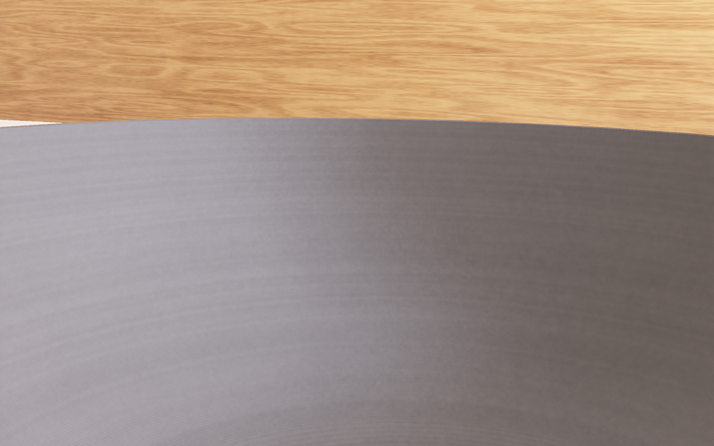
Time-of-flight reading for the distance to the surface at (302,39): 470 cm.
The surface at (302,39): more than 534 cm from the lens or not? No.
